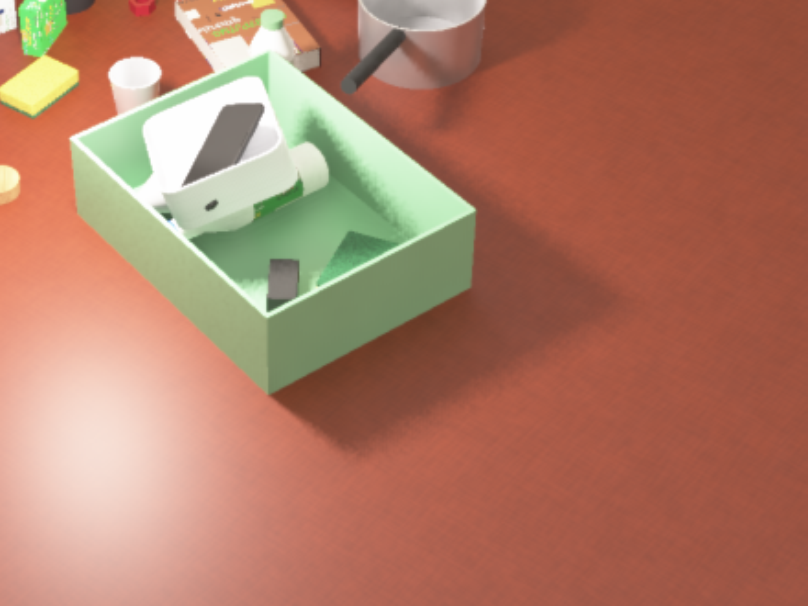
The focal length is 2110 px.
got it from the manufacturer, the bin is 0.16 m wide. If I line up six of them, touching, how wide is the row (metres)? 0.96
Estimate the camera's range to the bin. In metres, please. 2.41
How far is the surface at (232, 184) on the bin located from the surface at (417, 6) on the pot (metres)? 0.58
